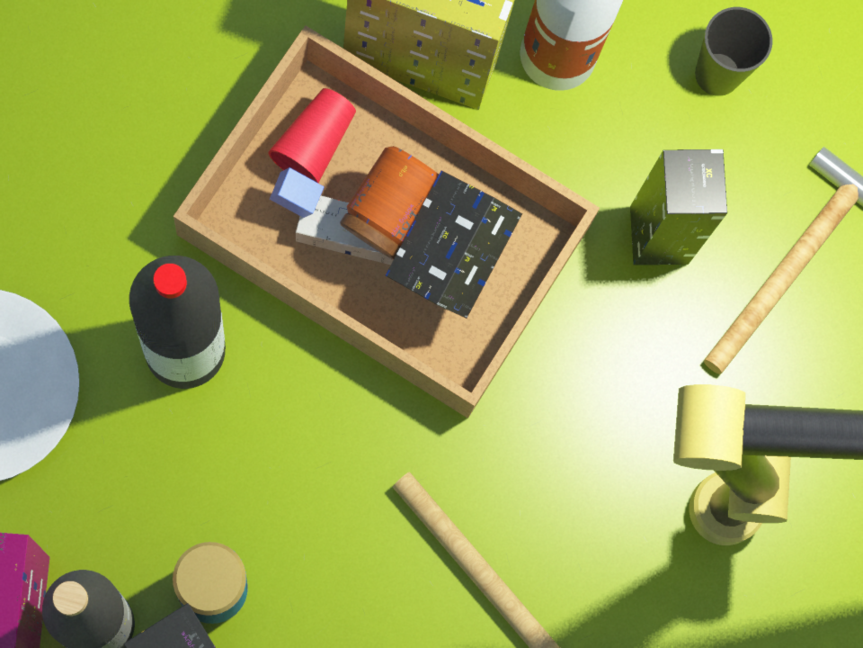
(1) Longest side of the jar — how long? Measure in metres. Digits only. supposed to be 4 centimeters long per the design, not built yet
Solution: 0.1
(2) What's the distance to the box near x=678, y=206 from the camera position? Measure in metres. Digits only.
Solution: 2.09
